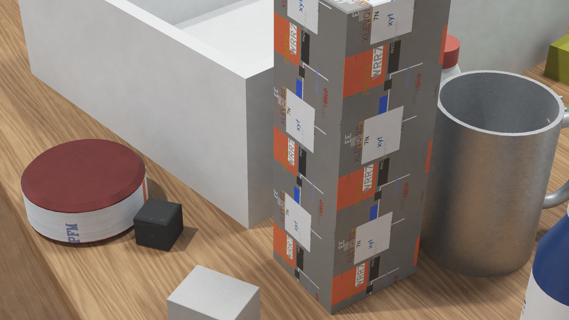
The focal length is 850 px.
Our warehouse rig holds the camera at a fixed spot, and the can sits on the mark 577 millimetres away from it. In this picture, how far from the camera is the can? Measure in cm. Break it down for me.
Distance ≈ 57.7 cm, as given
So the depth is 57.7 cm.
